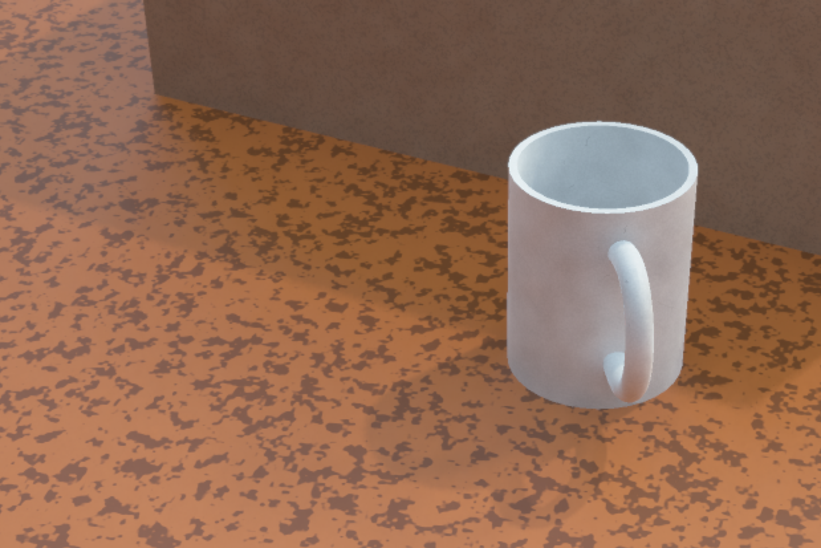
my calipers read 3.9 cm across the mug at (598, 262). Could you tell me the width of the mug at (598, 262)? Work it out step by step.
Physical size = 3.9 cm (given)
So the width is 3.9 cm.
